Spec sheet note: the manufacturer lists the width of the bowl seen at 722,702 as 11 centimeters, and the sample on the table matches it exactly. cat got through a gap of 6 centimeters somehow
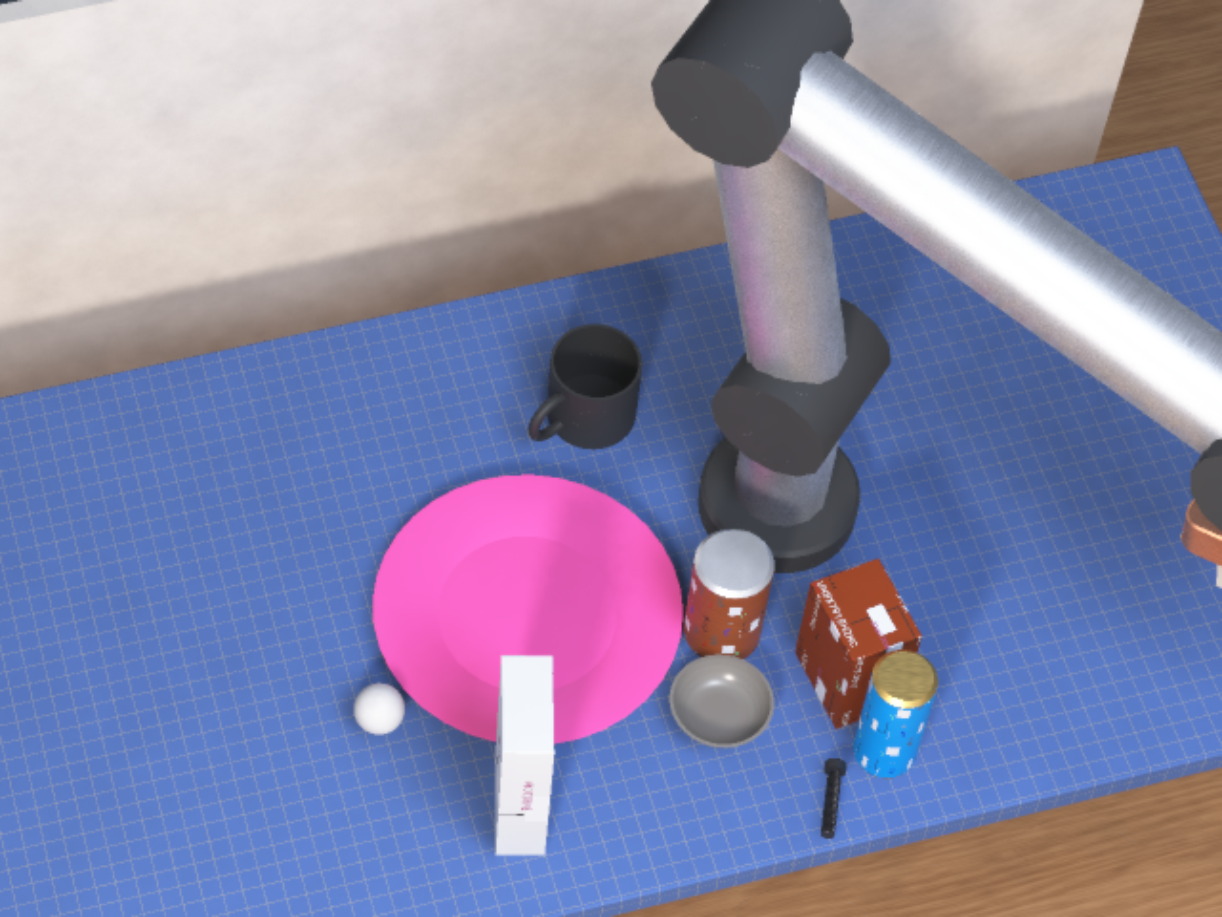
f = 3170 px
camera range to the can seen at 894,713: 330 centimeters.
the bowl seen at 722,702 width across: 11 centimeters.
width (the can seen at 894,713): 6 centimeters.
